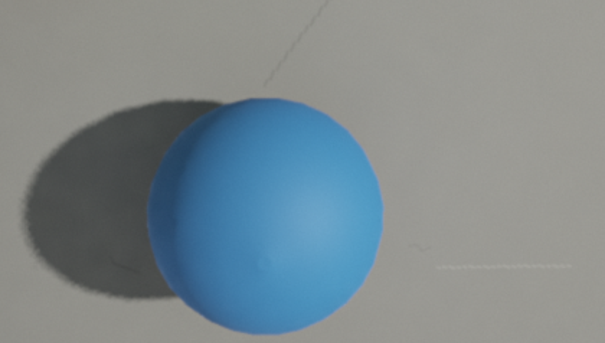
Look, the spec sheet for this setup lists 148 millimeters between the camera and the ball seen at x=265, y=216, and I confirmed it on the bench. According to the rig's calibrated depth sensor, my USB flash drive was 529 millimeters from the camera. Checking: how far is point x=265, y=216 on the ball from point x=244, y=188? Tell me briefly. Straight line: 7 millimeters.
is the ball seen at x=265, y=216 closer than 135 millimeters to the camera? no
